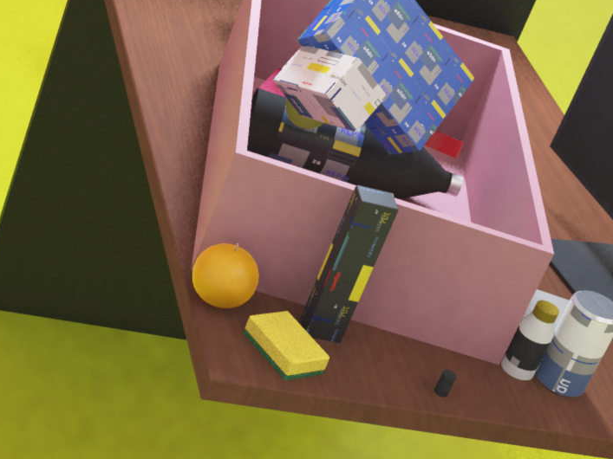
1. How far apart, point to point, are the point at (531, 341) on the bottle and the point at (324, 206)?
0.31 meters.
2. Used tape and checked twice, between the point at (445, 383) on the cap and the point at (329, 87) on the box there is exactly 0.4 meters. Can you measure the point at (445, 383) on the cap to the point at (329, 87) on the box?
0.4 meters.
